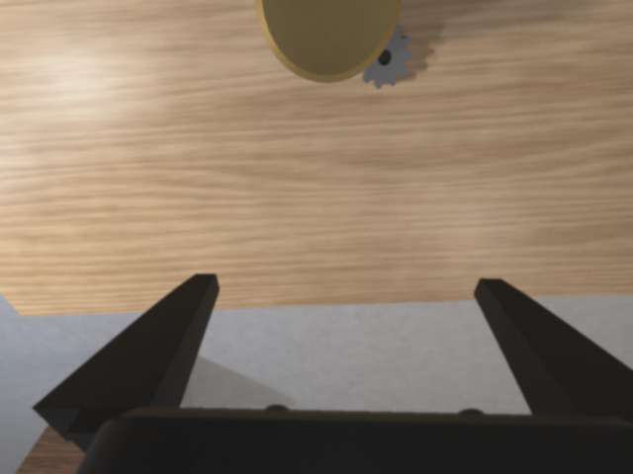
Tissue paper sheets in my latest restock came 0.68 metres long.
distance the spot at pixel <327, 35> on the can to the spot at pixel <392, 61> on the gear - 0.12 metres
